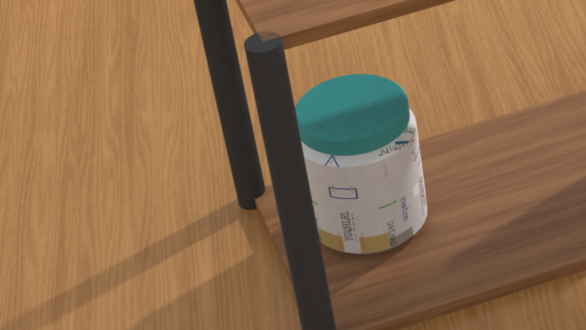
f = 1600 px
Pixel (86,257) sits 1111 mm from the camera.
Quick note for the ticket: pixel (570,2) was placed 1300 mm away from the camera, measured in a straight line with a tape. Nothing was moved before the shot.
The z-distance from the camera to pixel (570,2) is 1300 mm.
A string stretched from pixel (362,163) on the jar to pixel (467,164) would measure 138 mm.
